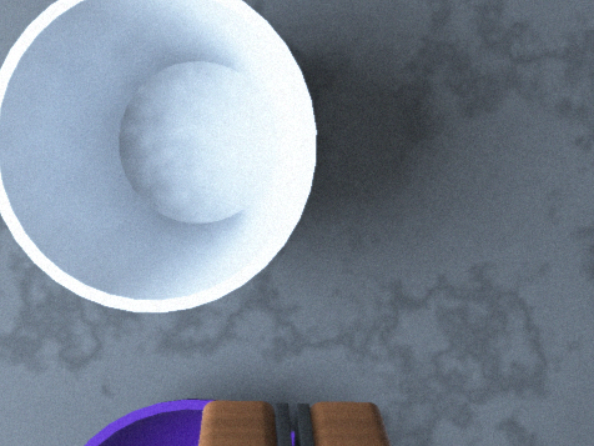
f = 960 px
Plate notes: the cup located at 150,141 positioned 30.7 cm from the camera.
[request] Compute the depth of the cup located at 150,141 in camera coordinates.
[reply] 30.7 cm
